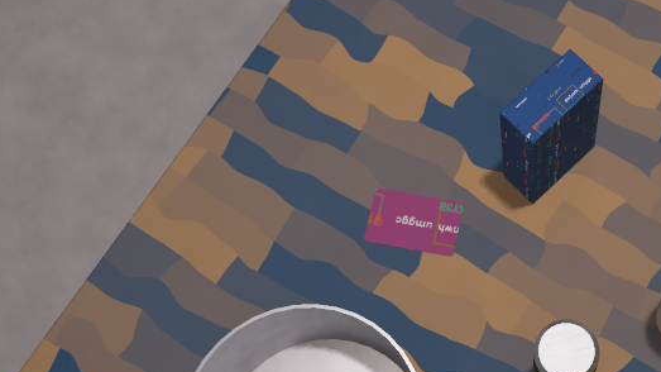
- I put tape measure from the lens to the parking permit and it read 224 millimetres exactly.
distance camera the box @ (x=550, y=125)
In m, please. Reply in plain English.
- Around 0.981 m.
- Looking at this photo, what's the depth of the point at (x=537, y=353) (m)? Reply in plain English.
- The depth is 0.949 m.
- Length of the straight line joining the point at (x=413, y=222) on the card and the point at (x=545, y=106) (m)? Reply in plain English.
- Just about 0.208 m.
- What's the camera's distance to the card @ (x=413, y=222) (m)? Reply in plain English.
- I'd estimate 1.141 m.
